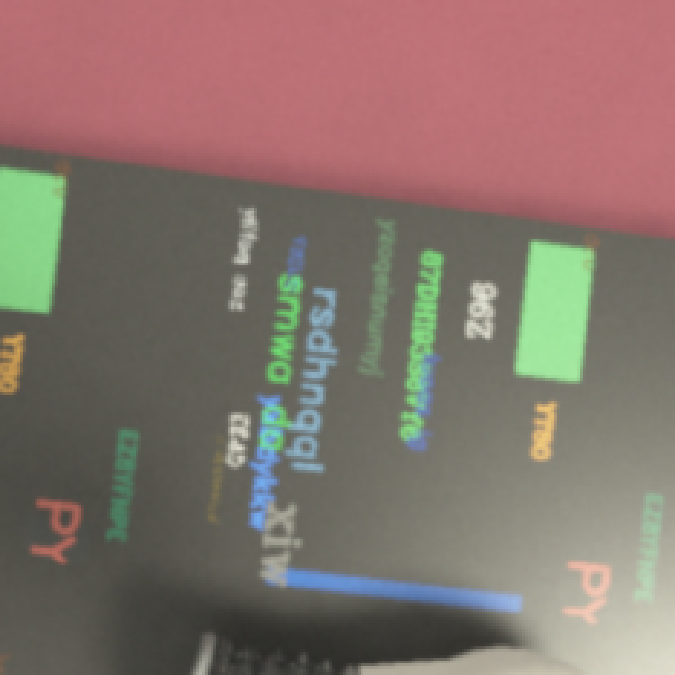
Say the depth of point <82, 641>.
Around 8 inches
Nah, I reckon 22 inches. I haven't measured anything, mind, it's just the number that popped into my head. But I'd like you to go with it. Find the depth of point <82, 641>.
Around 8 inches
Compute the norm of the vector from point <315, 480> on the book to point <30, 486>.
Around 2 inches
